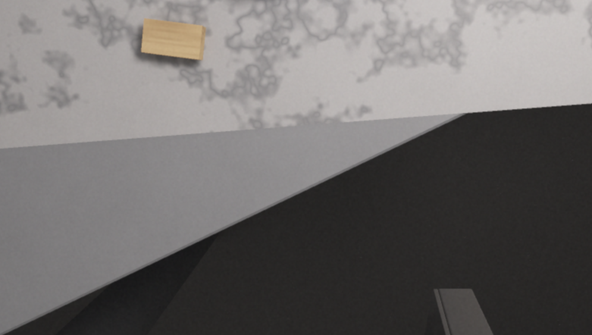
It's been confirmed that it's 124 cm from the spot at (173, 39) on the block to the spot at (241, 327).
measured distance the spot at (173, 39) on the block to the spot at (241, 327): 124 cm
